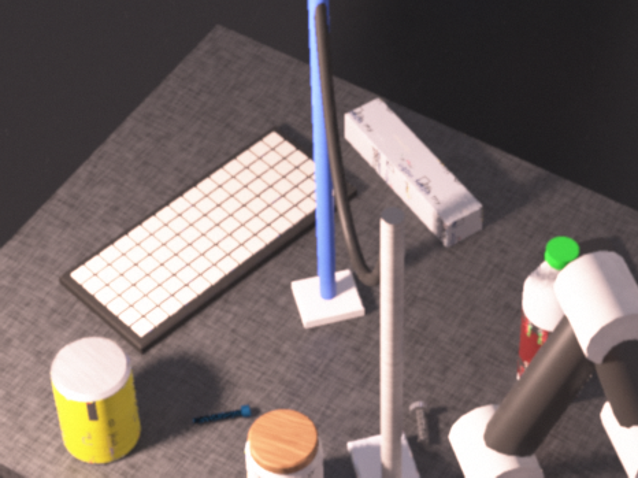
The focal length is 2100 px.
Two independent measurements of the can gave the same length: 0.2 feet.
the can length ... 0.2 feet
